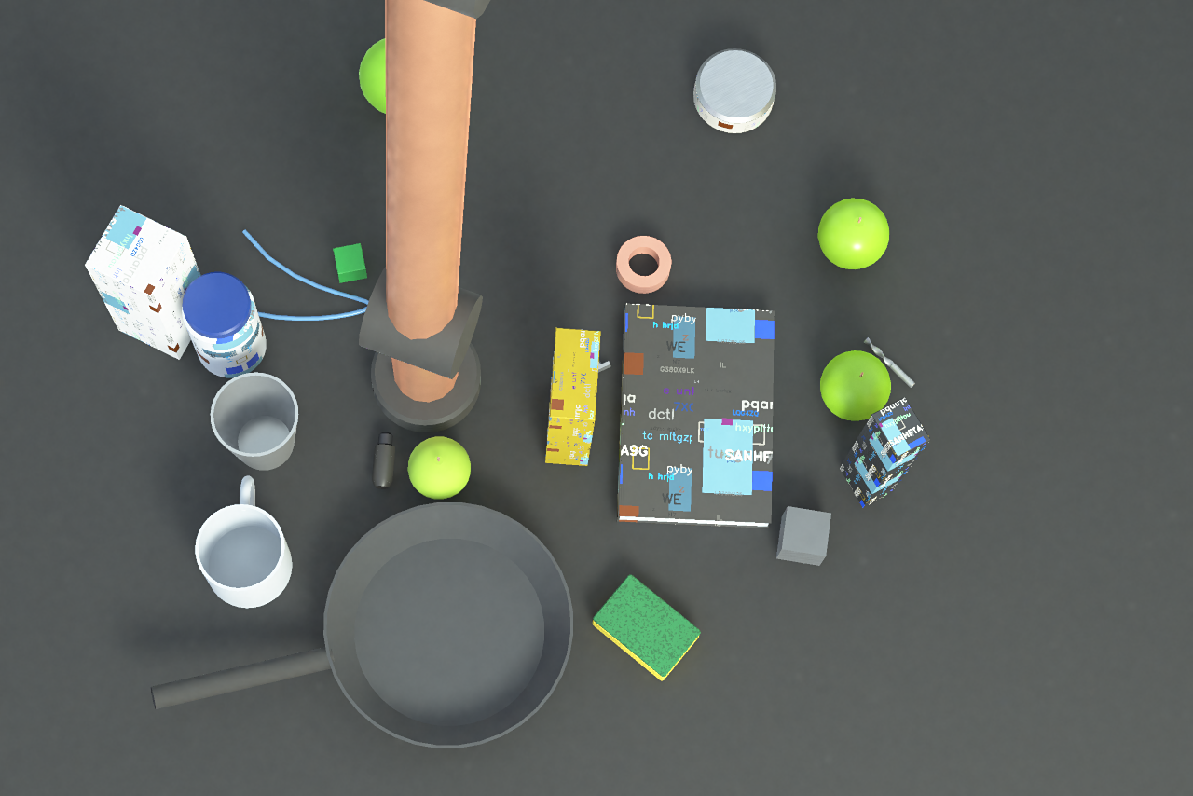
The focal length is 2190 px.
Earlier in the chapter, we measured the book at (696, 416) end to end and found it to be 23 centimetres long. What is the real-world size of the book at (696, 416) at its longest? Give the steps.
True size = 23.0 cm (from the question)
There's nothing to calculate: the length is 23.0 cm.
